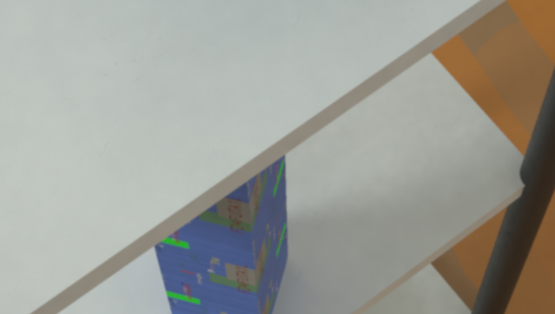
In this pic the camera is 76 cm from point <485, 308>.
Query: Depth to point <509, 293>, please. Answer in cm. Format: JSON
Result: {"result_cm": 73.6}
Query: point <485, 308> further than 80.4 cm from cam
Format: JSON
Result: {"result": false}
